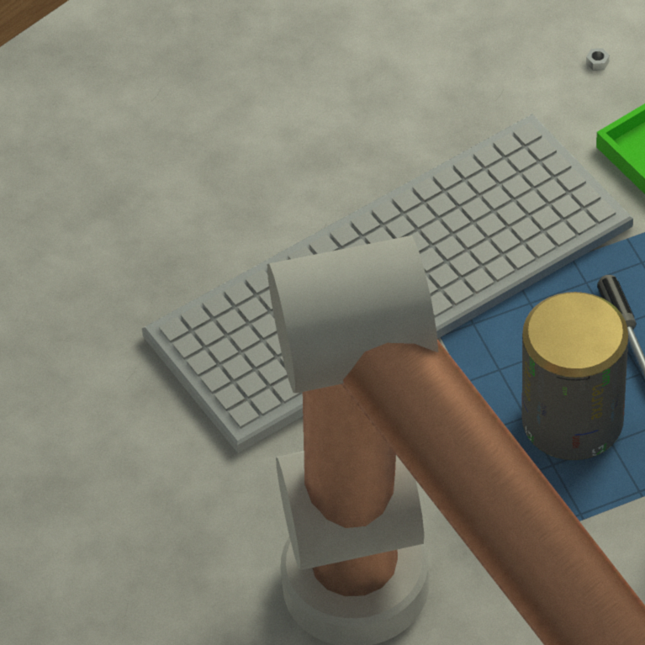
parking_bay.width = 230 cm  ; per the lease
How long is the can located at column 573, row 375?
The longest visible dimension of the can located at column 573, row 375 is 13 cm.
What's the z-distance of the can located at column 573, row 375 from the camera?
The range from the camera to the can located at column 573, row 375 is 207 cm.
